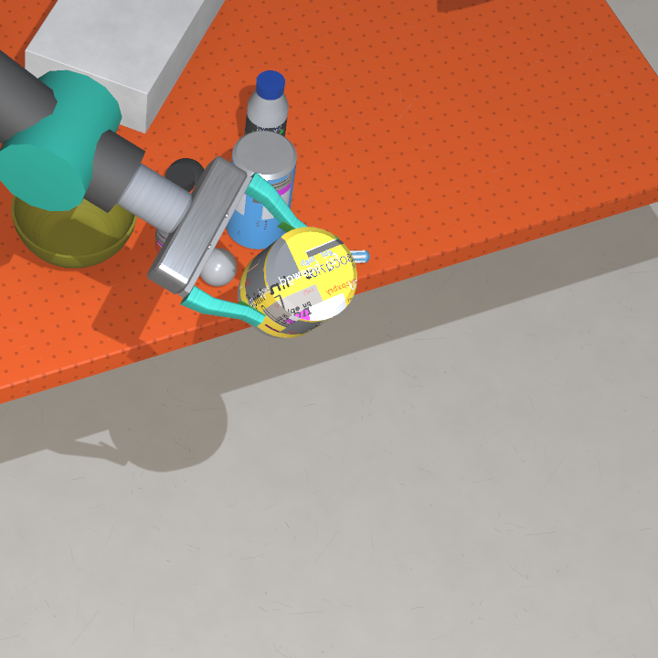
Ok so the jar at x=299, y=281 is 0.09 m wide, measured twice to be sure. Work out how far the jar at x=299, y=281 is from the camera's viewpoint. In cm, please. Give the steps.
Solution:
Real span = 9.0 cm (given)
Edges: (255, 308), (348, 250)
Span in the image = √((348 - 255)² + (308 - 250)²) = 110 px
Focal length ≈ 2420 px
Depth = focal length × real span / span in the image = 2420 × 9.0 / 110 = 198.0 cm
